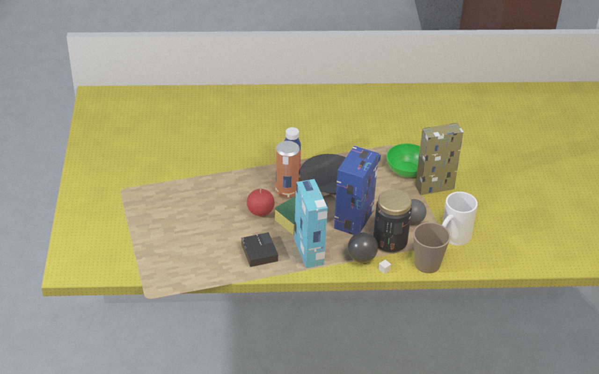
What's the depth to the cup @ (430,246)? The camera is separated from the cup @ (430,246) by 2.34 meters.
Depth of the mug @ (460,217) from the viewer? The distance from the camera to the mug @ (460,217) is 2.33 meters.
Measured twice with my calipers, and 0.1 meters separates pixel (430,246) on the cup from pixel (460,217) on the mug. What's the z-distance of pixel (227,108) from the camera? Pixel (227,108) sits 2.99 meters from the camera.
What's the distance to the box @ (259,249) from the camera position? Along the camera's viewing axis, the box @ (259,249) is 2.54 meters out.
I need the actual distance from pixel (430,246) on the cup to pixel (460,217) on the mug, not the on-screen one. Between pixel (430,246) on the cup and pixel (460,217) on the mug, the distance is 0.1 meters.
